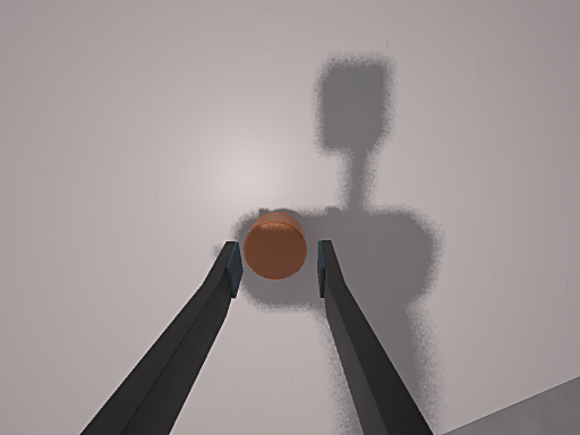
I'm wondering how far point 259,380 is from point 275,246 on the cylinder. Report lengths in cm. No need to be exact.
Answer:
12 centimeters.
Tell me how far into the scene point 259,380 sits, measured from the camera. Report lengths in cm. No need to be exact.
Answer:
19 centimeters.
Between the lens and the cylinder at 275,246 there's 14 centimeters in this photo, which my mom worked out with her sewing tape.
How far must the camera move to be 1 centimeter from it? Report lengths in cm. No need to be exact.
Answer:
13 centimeters.
